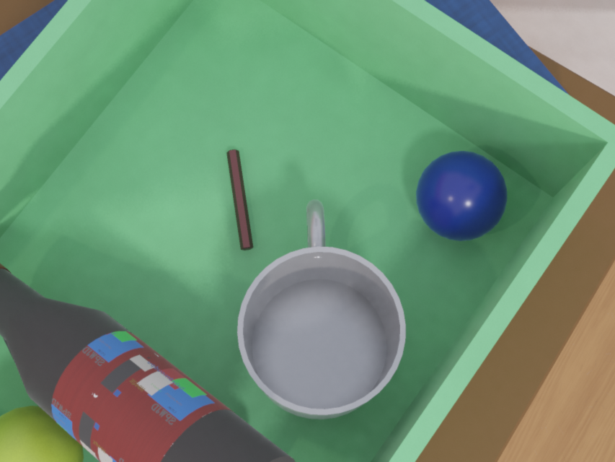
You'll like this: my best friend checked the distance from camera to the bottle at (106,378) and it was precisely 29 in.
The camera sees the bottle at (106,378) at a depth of 29 in.
